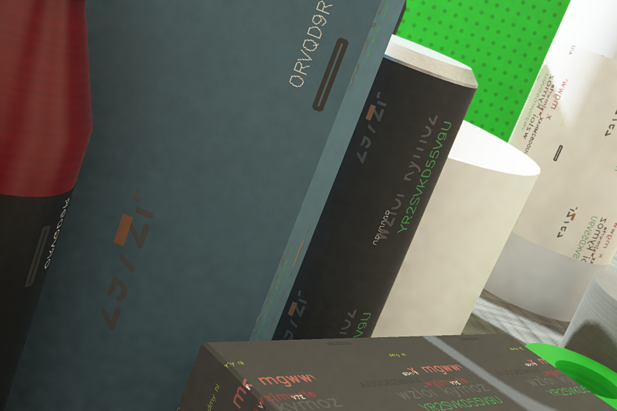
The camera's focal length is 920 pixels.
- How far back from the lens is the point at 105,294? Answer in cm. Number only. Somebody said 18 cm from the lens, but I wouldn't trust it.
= 24
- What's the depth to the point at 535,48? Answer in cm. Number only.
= 274
